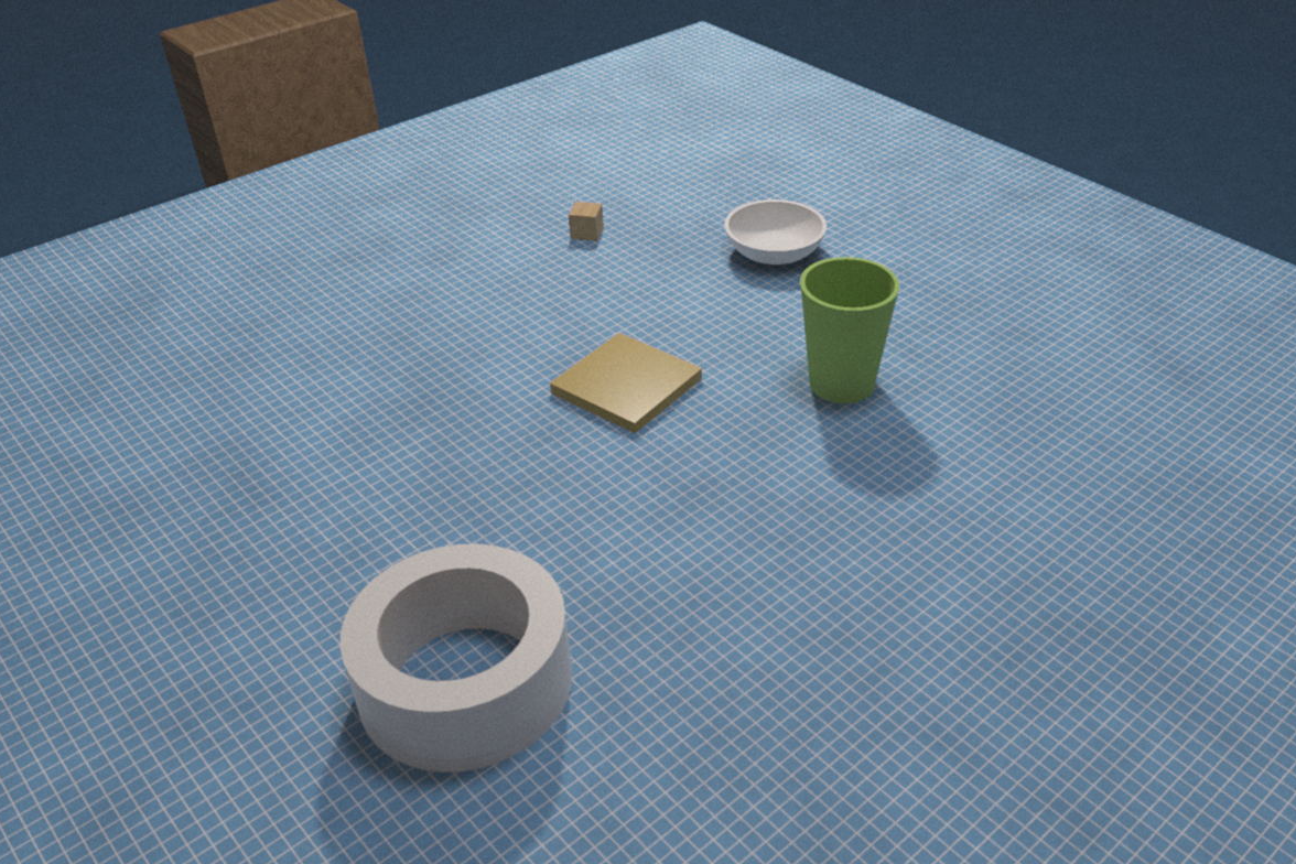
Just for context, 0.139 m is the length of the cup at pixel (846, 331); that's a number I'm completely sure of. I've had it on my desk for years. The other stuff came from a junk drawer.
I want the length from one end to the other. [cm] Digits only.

13.9

